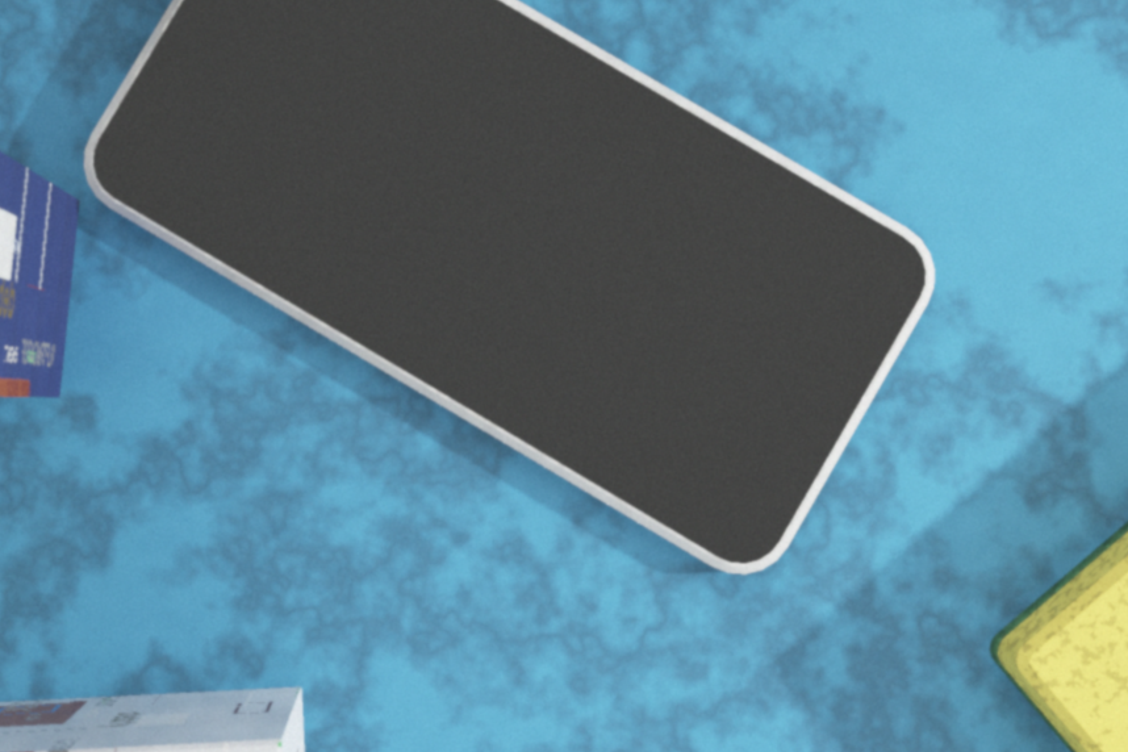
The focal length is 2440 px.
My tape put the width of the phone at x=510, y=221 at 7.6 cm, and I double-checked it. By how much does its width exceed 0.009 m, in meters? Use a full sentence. That comes to 0.067 m.
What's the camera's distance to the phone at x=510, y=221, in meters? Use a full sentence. The distance from the camera to the phone at x=510, y=221 is 0.479 m.
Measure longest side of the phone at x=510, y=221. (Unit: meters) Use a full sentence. The overall length of the phone at x=510, y=221 works out to 0.158 m.
